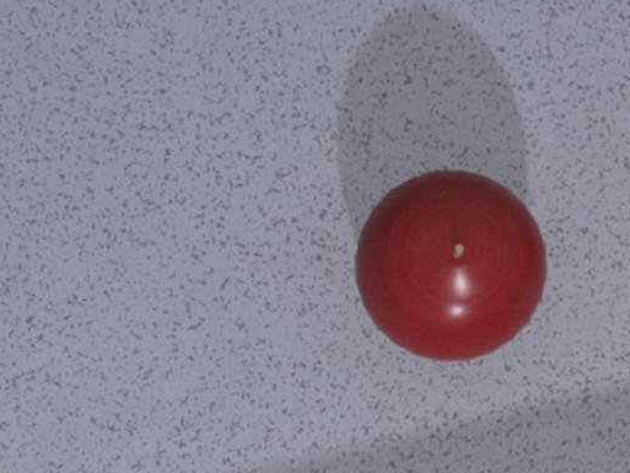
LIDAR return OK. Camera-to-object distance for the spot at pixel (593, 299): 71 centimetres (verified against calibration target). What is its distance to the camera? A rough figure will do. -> 71 centimetres
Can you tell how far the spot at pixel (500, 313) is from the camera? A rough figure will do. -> 66 centimetres
